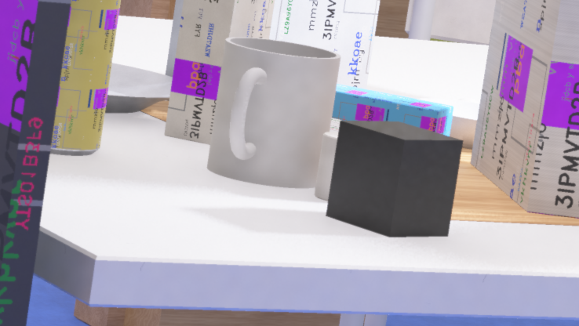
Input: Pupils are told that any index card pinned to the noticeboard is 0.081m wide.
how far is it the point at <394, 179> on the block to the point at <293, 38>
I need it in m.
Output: Approximately 0.49m
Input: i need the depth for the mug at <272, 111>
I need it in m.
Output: Approximately 2.05m
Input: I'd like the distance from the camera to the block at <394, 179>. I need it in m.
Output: Approximately 1.93m
